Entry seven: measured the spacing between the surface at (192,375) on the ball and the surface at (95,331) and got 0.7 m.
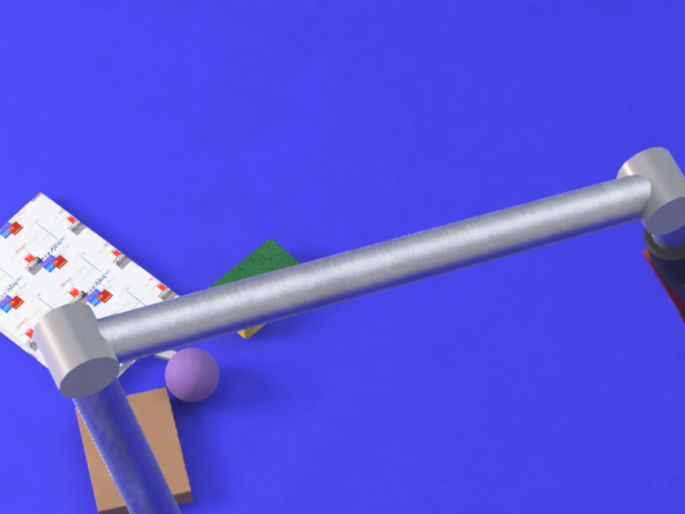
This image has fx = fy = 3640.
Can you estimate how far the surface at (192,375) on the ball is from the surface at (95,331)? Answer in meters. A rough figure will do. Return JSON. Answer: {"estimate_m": 0.7}
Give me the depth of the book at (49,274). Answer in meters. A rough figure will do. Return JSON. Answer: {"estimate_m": 3.2}
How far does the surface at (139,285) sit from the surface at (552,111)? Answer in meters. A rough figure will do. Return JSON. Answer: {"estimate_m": 0.4}
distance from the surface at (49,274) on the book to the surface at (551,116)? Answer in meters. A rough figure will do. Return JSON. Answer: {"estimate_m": 0.5}
